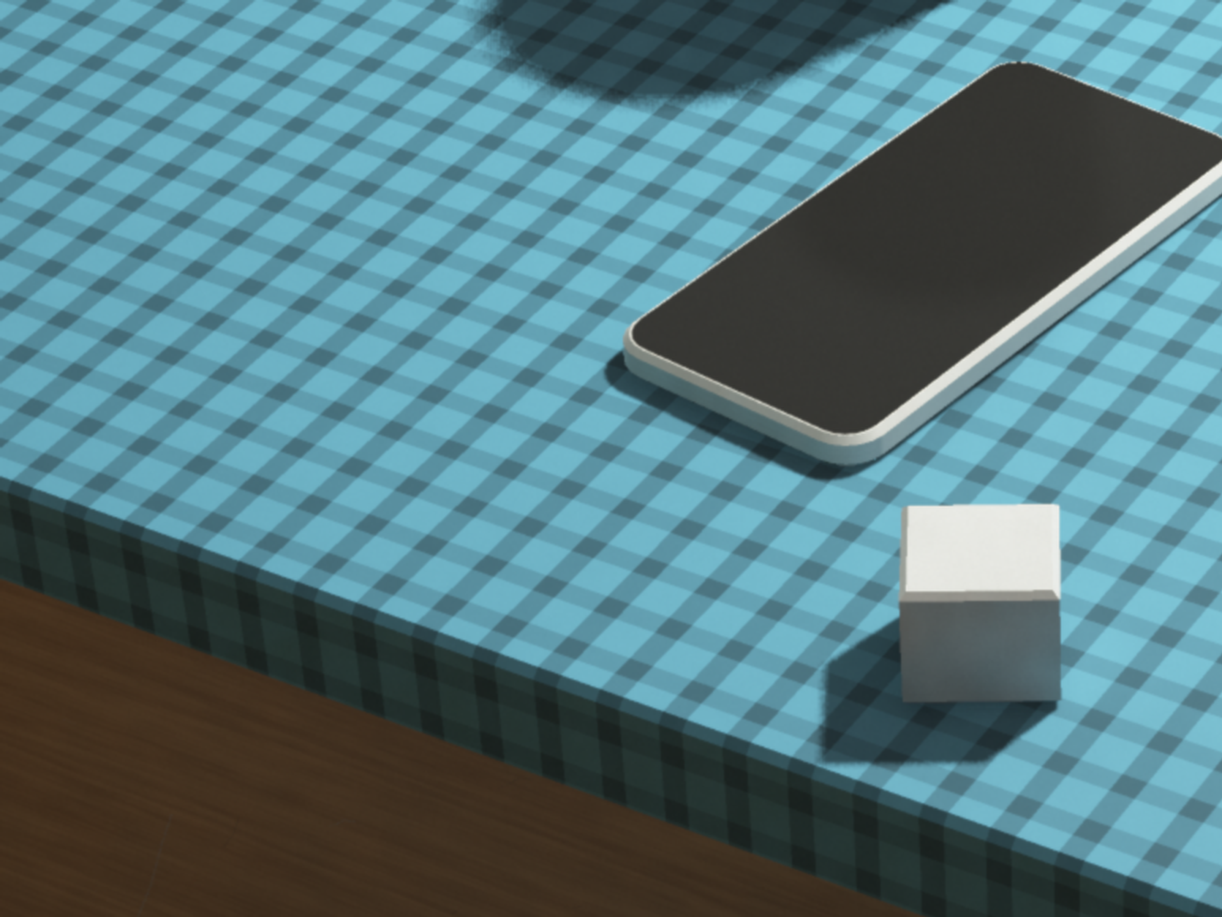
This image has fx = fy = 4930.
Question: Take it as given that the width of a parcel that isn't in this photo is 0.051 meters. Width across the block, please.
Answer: 0.032 meters

